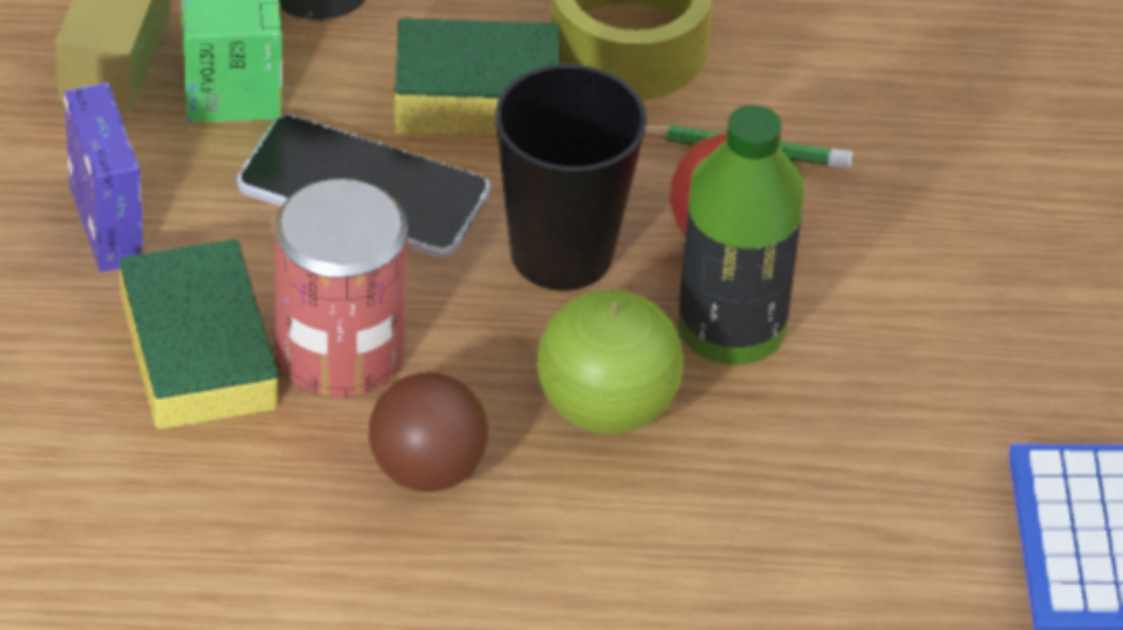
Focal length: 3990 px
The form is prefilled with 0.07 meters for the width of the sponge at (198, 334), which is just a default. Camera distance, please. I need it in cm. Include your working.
Actual span ≈ 7.4 cm
Endpoints: (135, 349), (260, 316)
Apparent span = √((260 - 135)² + (349 - 316)²) = 129 px
Depth = focal length × actual span / apparent span = 3990 × 7.4 / 129 = 228.9 cm
